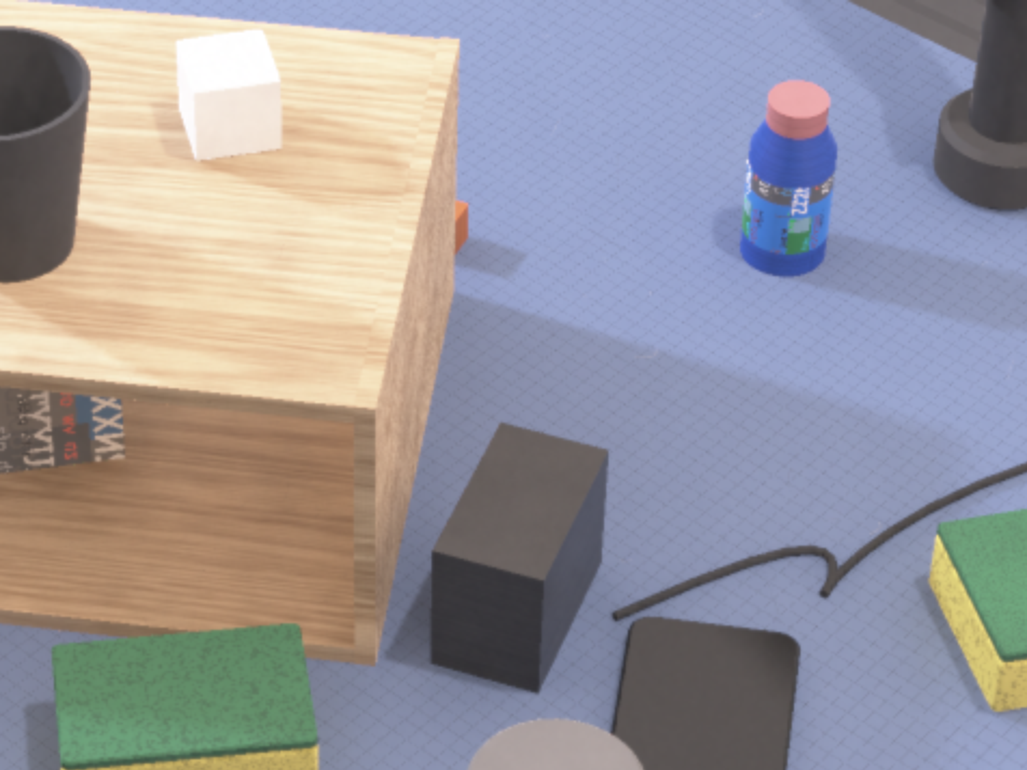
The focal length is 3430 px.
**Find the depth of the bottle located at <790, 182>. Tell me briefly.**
Approximately 1.69 metres.

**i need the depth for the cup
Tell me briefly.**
Somewhere near 1.44 metres.

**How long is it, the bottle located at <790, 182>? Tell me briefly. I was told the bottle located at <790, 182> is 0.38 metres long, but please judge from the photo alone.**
0.1 metres or so.

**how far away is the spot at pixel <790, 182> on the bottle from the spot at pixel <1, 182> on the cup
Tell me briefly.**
It's about 0.44 metres.

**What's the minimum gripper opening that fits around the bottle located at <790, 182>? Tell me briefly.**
0.04 metres

